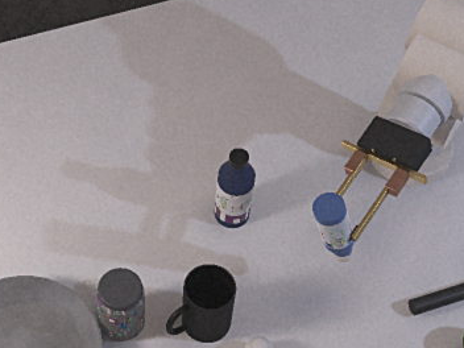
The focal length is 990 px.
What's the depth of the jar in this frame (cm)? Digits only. 139
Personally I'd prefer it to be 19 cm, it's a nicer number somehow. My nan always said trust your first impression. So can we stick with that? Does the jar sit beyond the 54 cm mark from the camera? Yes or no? yes
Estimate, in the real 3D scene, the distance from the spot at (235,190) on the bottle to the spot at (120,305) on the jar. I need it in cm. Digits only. 26
